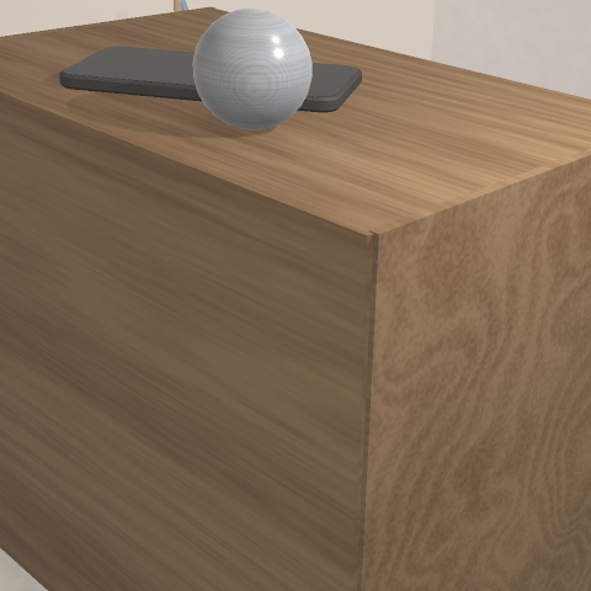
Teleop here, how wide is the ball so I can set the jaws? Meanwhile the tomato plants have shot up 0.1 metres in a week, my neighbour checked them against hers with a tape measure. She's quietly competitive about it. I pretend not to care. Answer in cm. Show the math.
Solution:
Distance from the camera ≈ 49.6 cm
Endpoints: (193, 69), (310, 69)
Size in pixels = 310 - 193 = 117 px
Focal length ≈ 1060 px
Physical size = distance from the camera * size in pixels / focal length = 49.6 * 117 / 1060 = 5.5 cm
